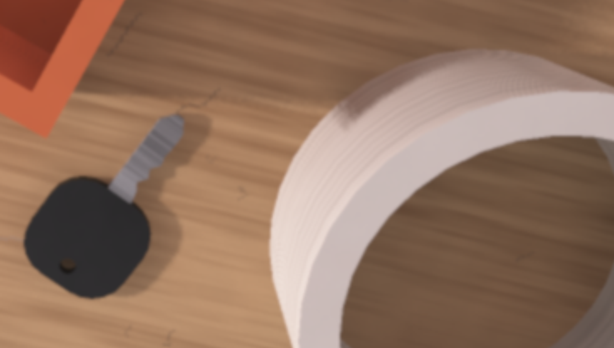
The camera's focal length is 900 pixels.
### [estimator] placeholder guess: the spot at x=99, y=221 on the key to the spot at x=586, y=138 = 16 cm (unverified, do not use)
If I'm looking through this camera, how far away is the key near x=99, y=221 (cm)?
Close to 20.7 centimetres.

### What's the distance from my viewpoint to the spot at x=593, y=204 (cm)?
22.8 centimetres.

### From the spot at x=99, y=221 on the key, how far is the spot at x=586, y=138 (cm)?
Roughly 11.5 centimetres in a straight line.

